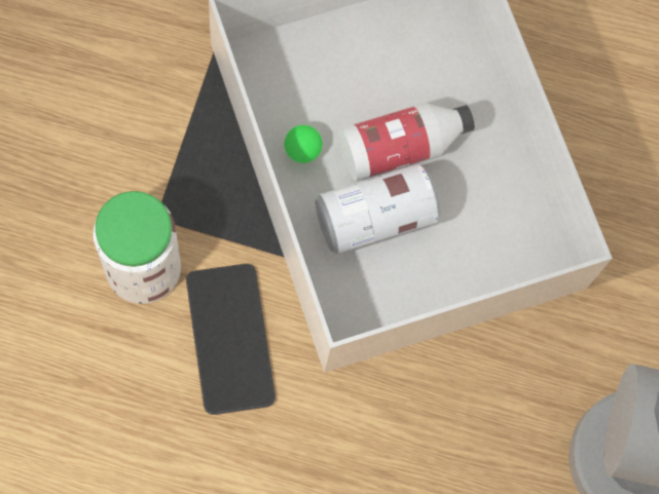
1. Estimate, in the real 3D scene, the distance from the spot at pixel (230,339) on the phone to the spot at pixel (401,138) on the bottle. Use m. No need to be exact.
0.3 m
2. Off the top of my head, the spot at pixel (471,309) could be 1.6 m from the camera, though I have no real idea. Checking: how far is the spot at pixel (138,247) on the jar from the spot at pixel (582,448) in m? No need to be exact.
0.5 m
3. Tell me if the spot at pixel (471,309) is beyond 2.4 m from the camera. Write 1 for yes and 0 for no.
0
